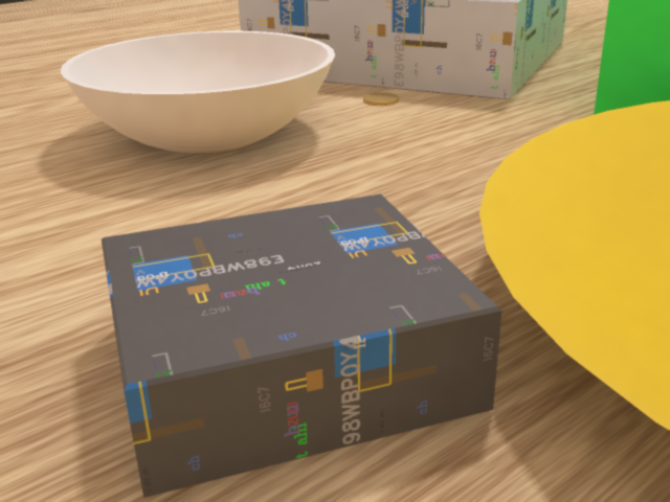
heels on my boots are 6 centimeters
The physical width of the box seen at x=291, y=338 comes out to 8 centimeters.
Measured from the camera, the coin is 40 centimeters away.
